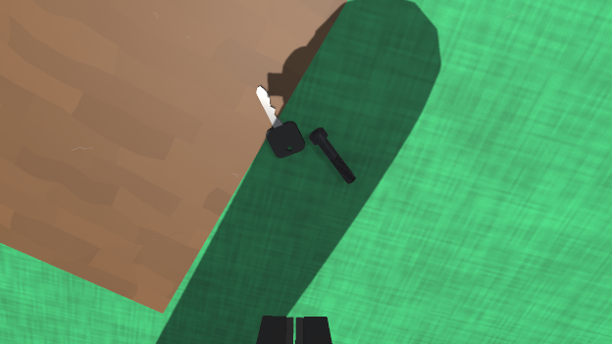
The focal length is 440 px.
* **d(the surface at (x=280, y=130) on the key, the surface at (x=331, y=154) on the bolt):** 39 mm
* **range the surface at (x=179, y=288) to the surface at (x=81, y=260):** 87 mm
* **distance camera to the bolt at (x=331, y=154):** 305 mm
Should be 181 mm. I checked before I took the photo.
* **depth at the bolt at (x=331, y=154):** 181 mm
